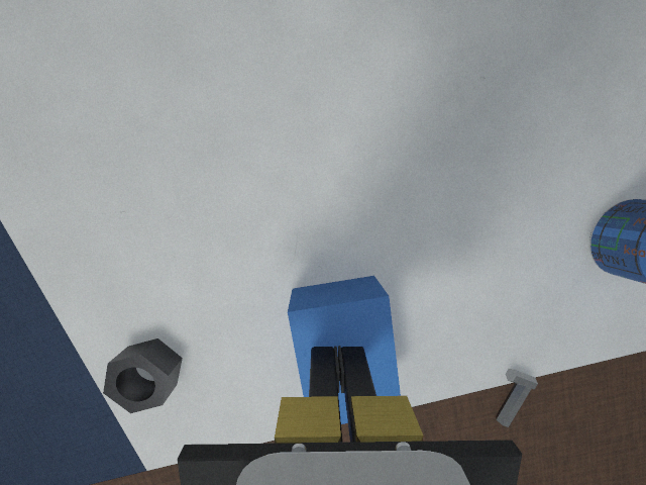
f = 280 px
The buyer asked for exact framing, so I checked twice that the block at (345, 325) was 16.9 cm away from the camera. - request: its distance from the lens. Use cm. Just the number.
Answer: 16.9
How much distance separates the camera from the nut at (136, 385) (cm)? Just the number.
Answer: 20.7
